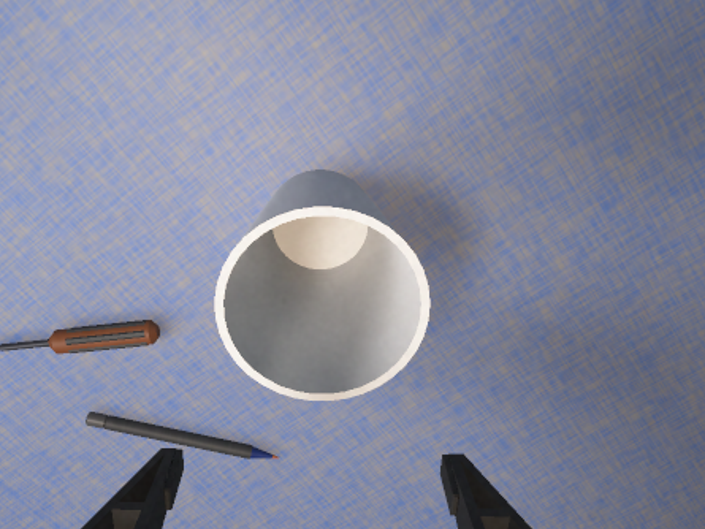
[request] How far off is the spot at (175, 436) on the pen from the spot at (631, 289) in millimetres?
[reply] 246 mm.
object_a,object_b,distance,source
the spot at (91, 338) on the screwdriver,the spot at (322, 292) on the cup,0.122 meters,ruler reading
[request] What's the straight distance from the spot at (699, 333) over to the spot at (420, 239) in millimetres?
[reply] 162 mm.
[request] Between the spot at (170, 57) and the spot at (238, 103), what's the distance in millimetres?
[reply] 36 mm.
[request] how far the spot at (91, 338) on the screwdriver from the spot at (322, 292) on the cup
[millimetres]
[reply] 122 mm.
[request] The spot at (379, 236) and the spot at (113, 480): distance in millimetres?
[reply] 222 mm.
